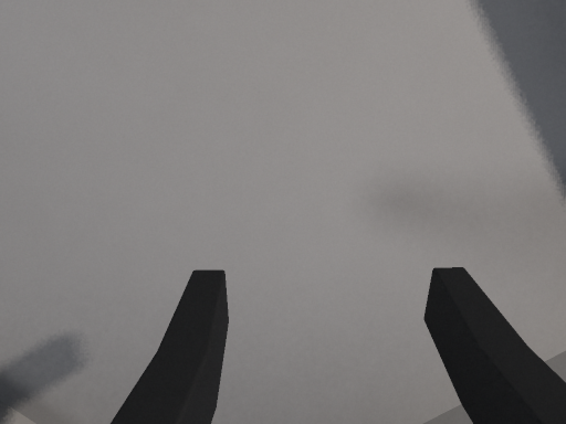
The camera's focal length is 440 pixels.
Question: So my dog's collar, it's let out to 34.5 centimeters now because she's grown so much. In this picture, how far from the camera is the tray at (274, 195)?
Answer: 15.4 centimeters

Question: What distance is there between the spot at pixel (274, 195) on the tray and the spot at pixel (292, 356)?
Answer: 7.5 centimeters

